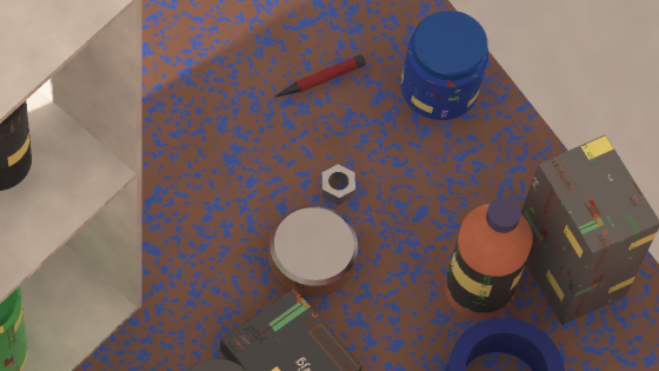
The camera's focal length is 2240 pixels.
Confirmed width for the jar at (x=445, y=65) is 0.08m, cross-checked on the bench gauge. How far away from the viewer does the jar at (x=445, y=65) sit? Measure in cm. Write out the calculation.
True size = 8.0 cm (as stated)
Endpoints: (406, 54), (482, 75)
Size in pixels = √((482 − 406)² + (75 − 54)²) = 79 px
Depth = focal length × true size / size in pixels = 2240 × 8.0 / 79 = 226.8 cm
